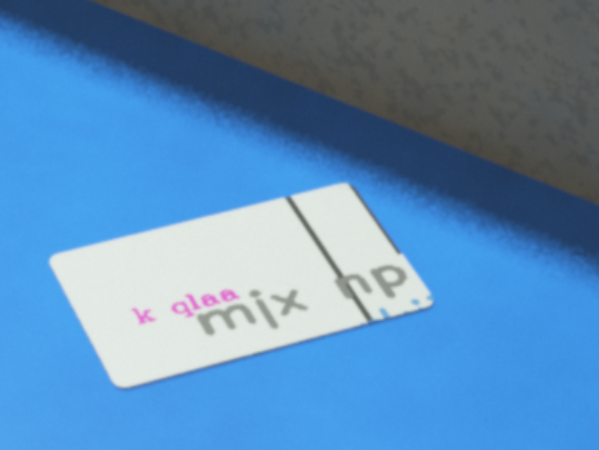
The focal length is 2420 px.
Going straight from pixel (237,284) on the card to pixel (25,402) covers 6.7cm.
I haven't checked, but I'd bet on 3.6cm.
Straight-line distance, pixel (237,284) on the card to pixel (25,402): 6.7cm.
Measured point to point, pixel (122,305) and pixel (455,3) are 12cm apart.
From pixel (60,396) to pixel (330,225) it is 9.3cm.
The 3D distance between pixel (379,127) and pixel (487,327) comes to 8.7cm.
